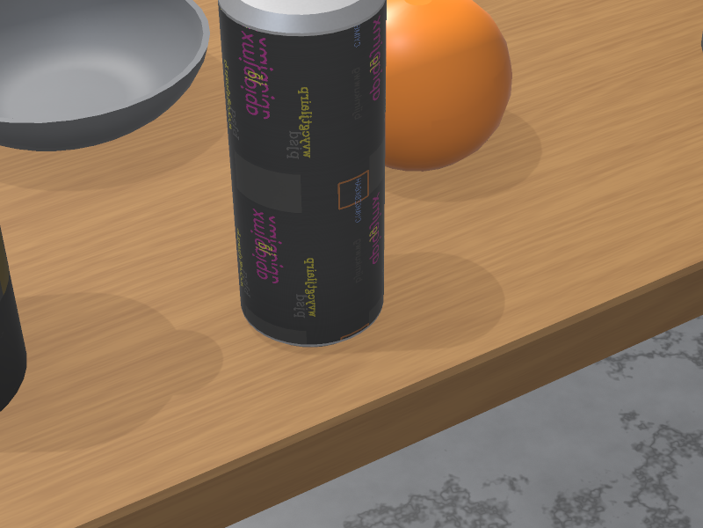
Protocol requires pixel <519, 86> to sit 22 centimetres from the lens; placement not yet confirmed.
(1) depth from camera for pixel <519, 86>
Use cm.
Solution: Measured from the camera, pixel <519, 86> is 63.5 centimetres away.
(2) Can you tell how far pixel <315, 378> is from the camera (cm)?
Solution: The camera is separated from pixel <315, 378> by 48.4 centimetres.
